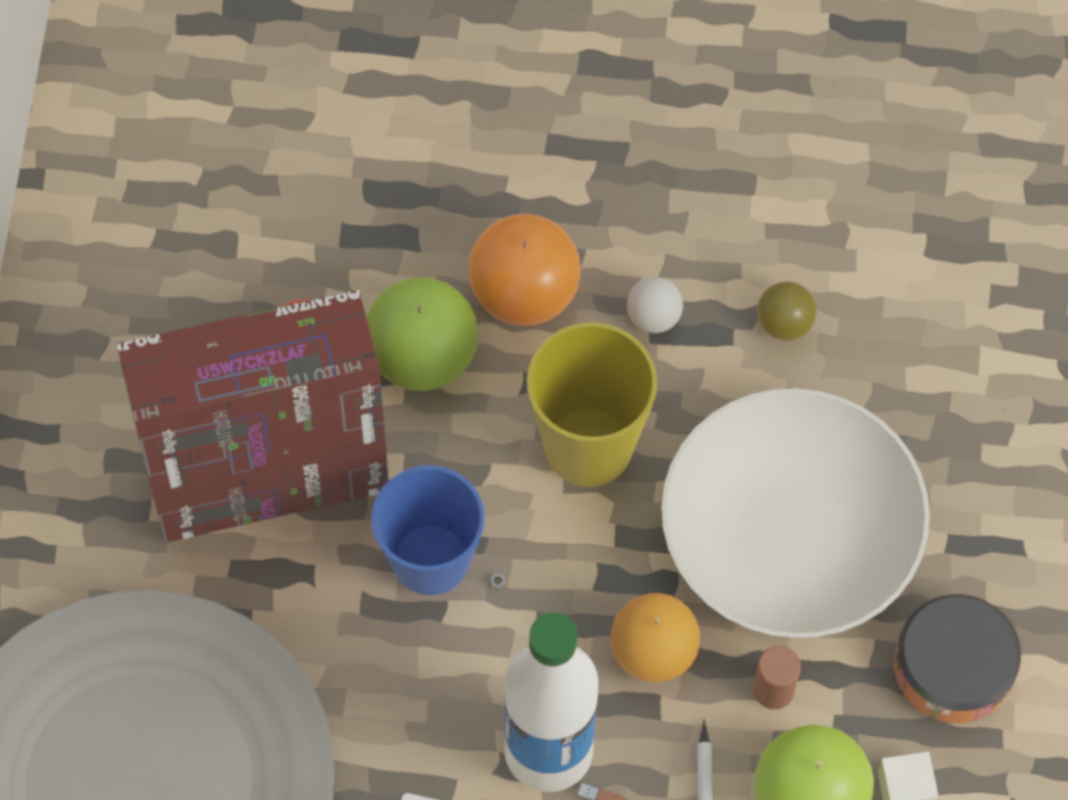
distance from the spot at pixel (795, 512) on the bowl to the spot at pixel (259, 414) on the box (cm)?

40 centimeters

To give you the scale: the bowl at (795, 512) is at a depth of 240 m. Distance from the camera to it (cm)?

I think there's been a mix-up: it looks like 241 centimeters, not 240 m.

